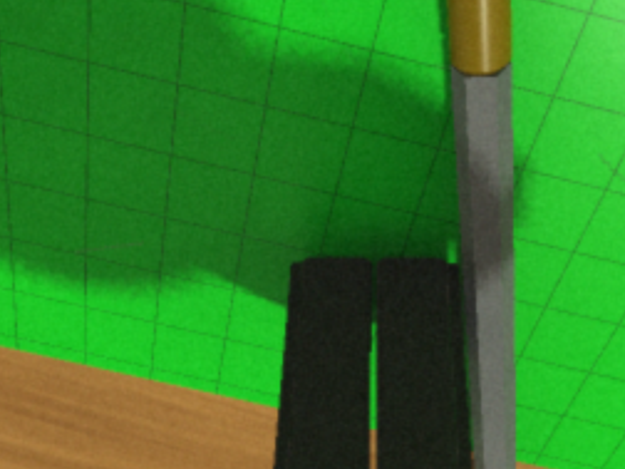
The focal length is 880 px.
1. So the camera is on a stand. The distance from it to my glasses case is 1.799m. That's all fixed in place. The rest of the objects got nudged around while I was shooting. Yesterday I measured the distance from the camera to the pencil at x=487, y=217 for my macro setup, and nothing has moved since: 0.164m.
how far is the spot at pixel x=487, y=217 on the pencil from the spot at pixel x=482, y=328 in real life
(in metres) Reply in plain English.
I get 0.03m.
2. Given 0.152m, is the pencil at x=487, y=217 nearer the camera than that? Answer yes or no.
no
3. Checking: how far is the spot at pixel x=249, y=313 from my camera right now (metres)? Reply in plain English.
The depth is 0.205m.
